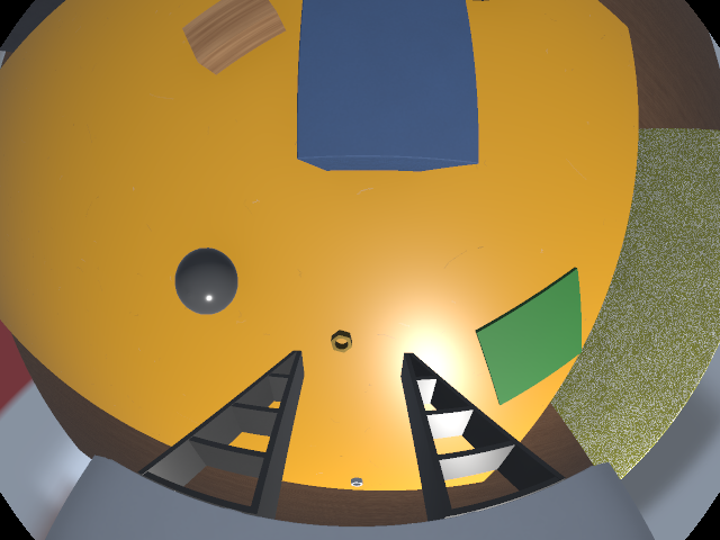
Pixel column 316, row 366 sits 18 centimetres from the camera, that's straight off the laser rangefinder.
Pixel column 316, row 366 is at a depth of 18 centimetres.
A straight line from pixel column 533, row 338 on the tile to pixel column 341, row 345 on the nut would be 15 centimetres long.
